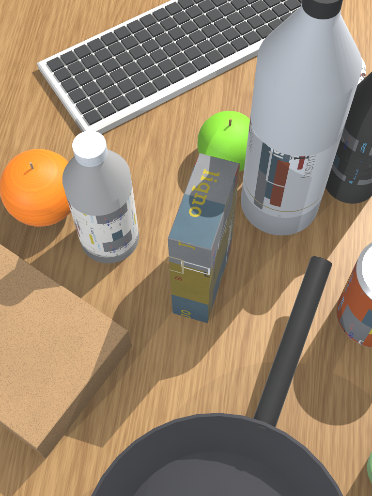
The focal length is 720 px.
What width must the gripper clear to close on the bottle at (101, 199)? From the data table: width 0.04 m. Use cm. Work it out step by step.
True size ≈ 4.0 cm (your figure)
There's nothing to calculate: the width is 4.0 cm.
